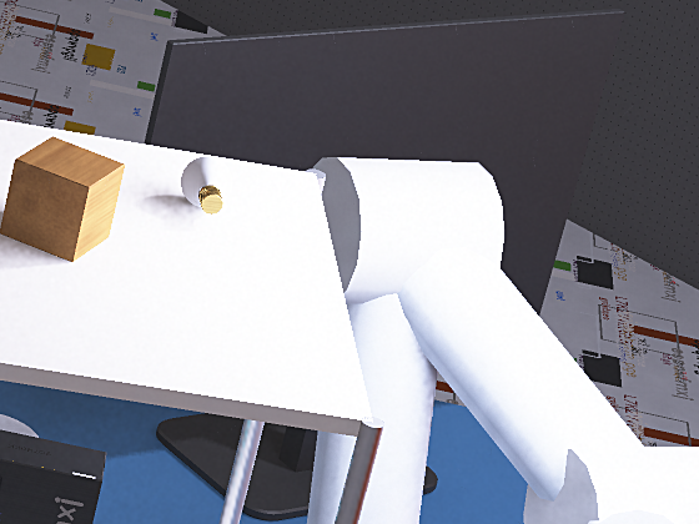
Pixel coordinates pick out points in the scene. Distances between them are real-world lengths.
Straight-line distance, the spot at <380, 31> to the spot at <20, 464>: 3.3 ft.
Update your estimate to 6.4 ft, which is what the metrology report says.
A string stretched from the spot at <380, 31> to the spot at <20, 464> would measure 6.4 ft.
